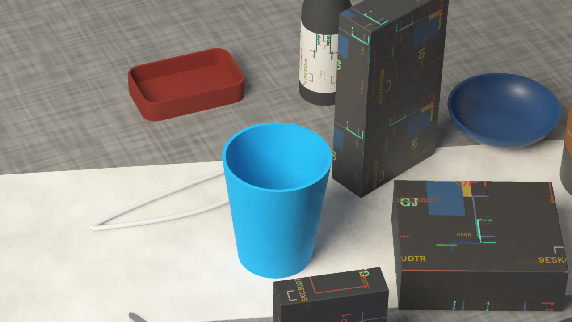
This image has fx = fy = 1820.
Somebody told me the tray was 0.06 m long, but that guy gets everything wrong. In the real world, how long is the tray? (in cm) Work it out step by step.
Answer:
Depth ≈ 169.5 cm
Edges: (131, 97), (241, 71)
Size in pixels = √((241 − 131)² + (97 − 71)²) = 113 px
Real size = depth × size in pixels / focal length = 169.5 × 113 / 1820 = 10.5 cm
